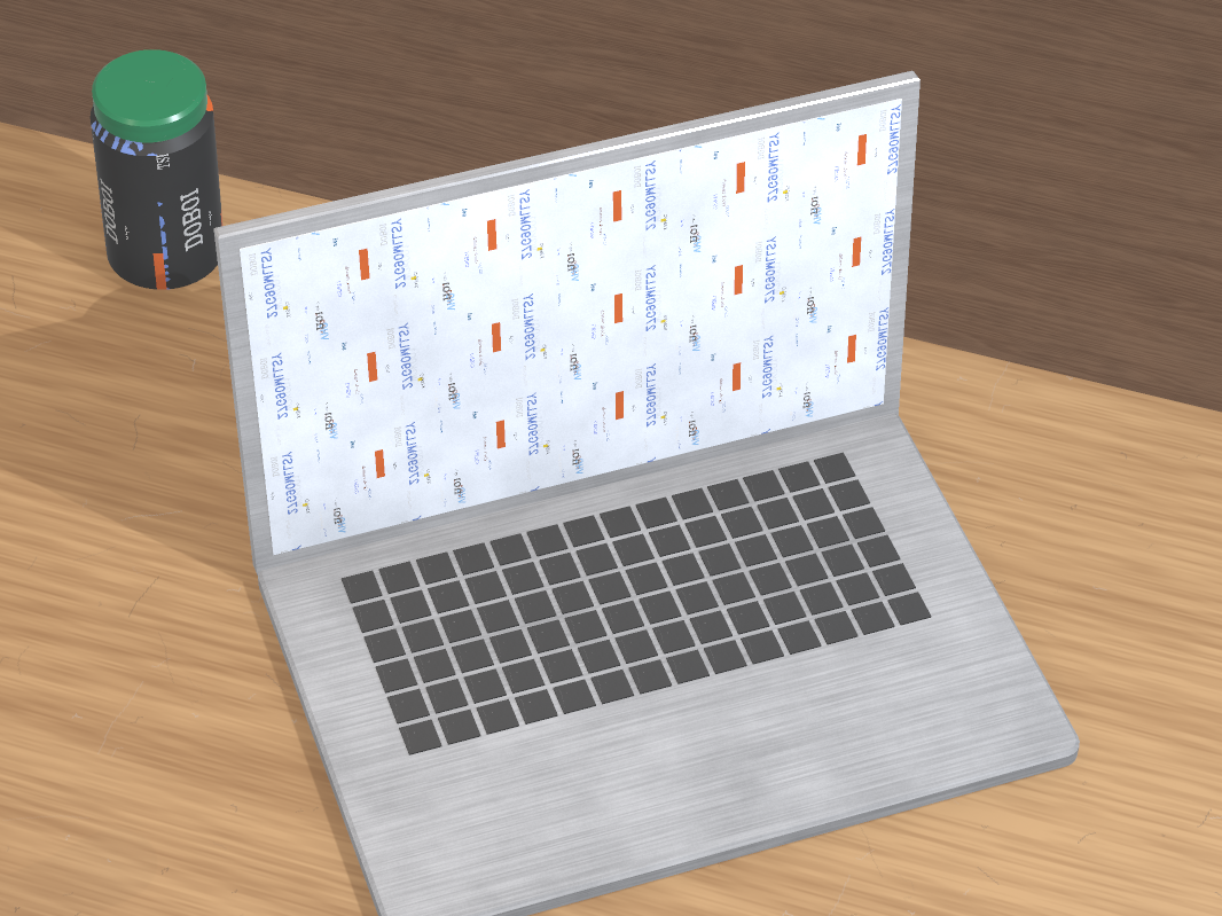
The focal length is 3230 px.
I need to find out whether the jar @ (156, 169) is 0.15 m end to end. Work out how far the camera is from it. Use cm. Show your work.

Physical size ≈ 12.9 cm
Edge pixels: (144, 51), (171, 288)
Size in the image = √((171 - 144)² + (288 - 51)²) = 239 px
Distance from the camera = focal length × physical size / size in the image = 3230 × 12.9 / 239 = 174.3 cm
